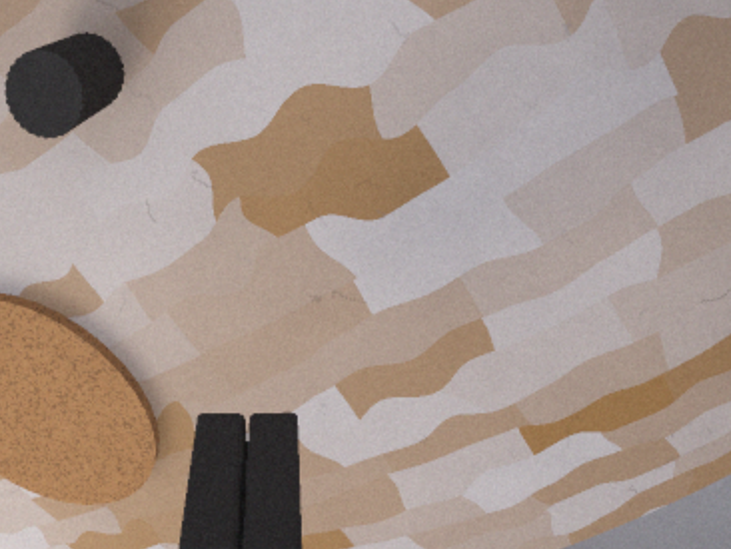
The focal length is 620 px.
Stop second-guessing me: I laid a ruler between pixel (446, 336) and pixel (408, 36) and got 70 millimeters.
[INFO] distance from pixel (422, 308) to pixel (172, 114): 71 millimeters
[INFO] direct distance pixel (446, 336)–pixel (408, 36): 70 millimeters
